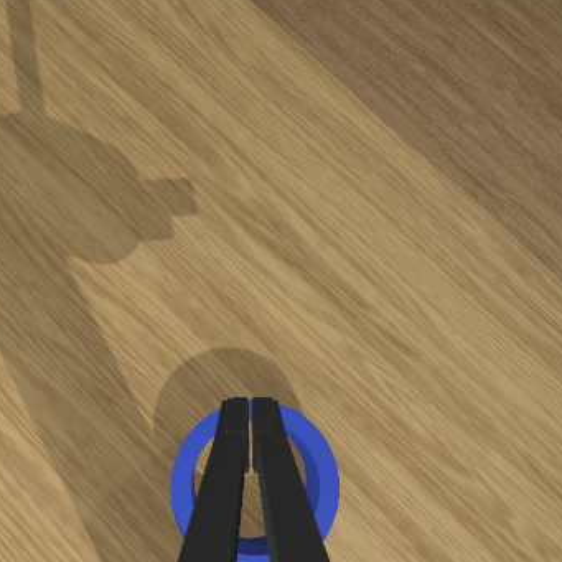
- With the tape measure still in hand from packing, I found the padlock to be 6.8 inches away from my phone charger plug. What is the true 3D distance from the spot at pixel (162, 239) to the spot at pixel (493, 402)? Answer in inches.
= 10.6
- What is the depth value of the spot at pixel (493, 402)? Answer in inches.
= 14.8
